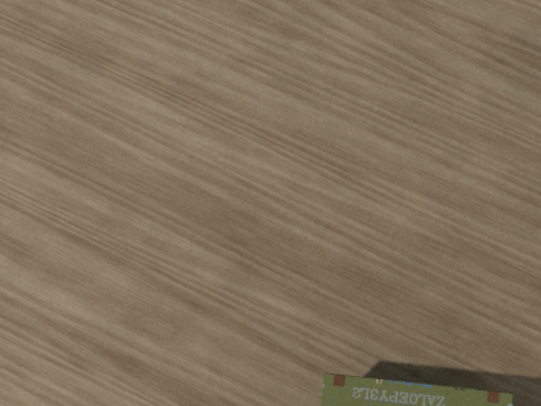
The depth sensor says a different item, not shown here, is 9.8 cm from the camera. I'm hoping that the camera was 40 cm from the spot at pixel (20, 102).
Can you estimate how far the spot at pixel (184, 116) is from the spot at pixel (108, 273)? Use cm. About 12.7 cm.
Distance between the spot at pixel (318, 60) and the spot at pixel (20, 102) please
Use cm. Around 20.6 cm.
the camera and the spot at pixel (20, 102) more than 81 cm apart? yep
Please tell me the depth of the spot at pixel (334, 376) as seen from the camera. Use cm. 96.6 cm or so.
